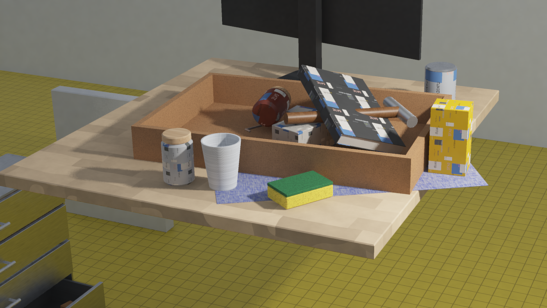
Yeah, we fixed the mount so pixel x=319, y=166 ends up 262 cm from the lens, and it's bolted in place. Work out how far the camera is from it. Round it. 262 cm.
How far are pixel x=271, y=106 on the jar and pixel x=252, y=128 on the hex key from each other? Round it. 12 cm.
